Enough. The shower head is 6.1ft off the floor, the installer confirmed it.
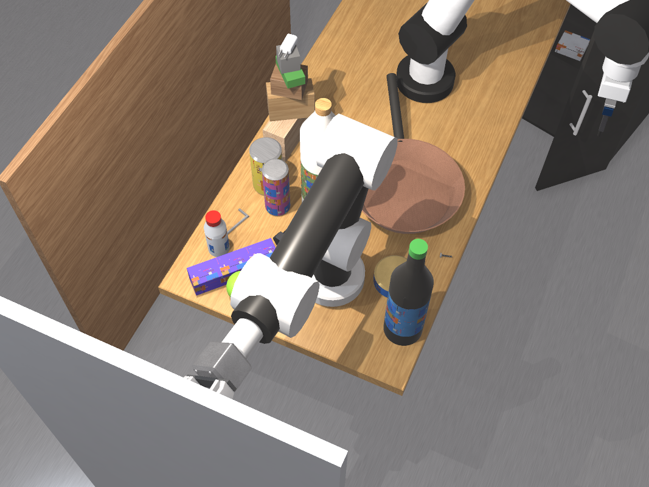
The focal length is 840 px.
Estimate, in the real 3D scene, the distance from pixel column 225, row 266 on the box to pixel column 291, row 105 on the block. 1.2ft.
